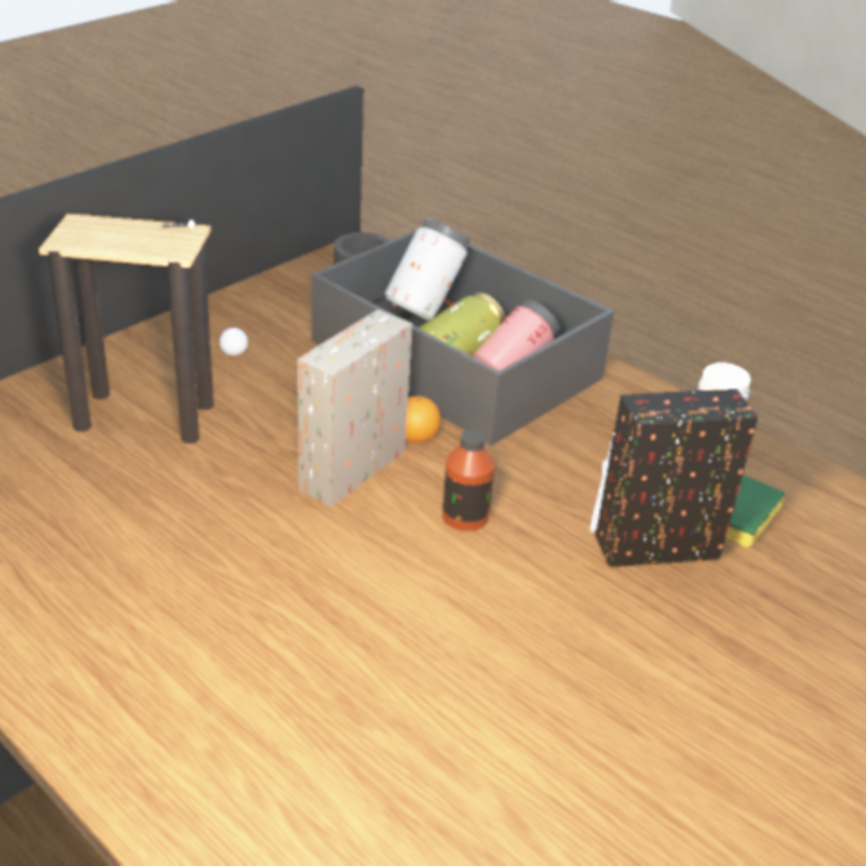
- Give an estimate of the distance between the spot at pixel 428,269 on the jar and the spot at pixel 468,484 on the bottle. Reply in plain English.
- About 0.4 m.
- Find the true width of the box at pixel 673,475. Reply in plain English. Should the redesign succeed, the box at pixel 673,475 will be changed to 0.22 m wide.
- I'd say 0.16 m.
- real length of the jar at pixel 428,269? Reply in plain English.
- I'd put the jar at pixel 428,269 at 0.13 m.
